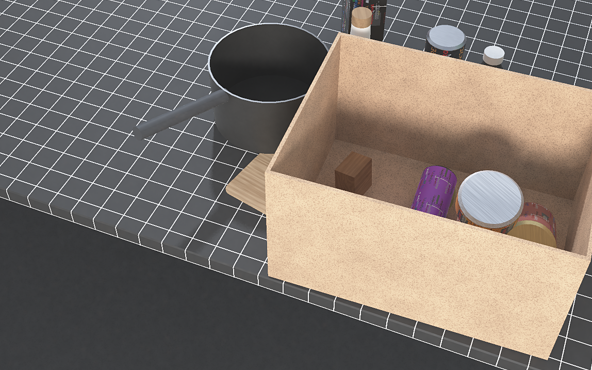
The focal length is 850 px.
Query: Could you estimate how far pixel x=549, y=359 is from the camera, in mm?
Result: approximately 1138 mm
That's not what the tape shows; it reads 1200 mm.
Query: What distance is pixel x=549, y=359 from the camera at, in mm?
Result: 1200 mm
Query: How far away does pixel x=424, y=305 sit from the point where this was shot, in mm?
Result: approximately 1205 mm
